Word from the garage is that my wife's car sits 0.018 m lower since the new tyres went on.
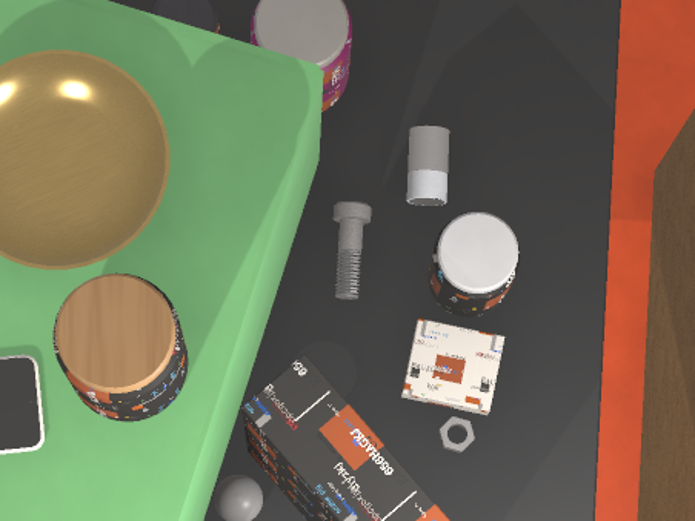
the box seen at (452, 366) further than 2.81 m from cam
No.
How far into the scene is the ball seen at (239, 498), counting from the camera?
2.07 m.
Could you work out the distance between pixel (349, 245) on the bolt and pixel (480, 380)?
0.15 m.
